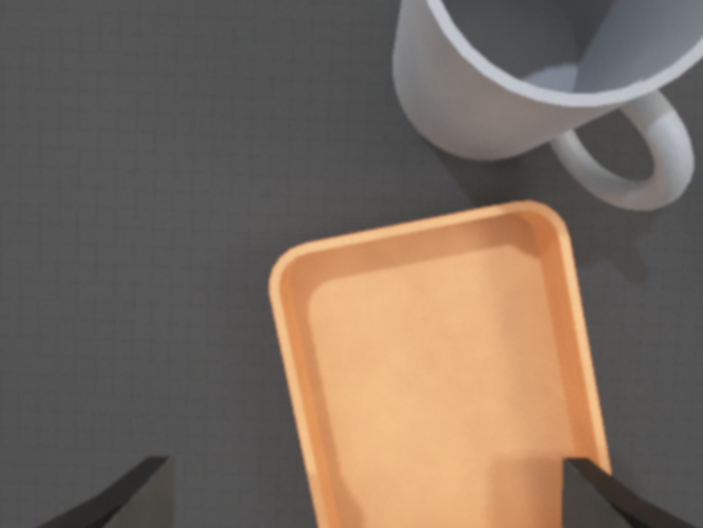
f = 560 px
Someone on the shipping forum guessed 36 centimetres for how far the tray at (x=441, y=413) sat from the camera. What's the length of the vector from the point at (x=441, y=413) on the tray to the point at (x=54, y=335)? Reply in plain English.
A straight line from the point at (x=441, y=413) on the tray to the point at (x=54, y=335) would be 17.9 centimetres long.
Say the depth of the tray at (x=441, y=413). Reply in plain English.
The tray at (x=441, y=413) sits 25.3 centimetres from the camera.
